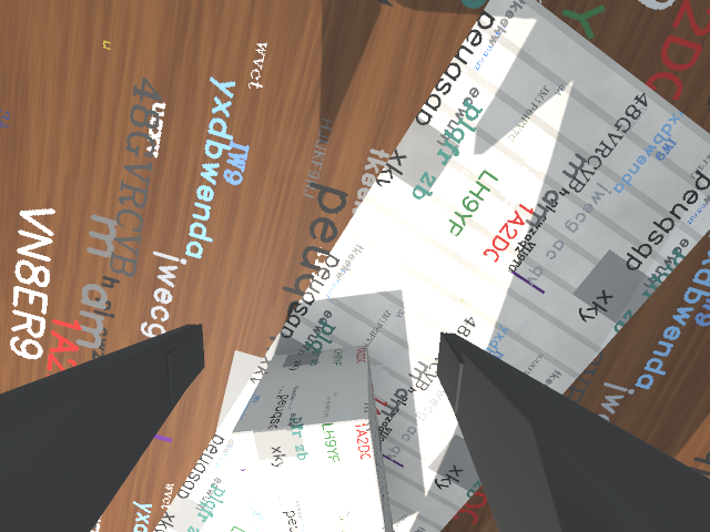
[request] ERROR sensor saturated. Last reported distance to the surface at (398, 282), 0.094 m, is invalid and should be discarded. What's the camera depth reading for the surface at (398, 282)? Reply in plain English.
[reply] About 0.255 m.
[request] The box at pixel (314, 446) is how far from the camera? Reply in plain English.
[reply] Looks like 0.185 m.
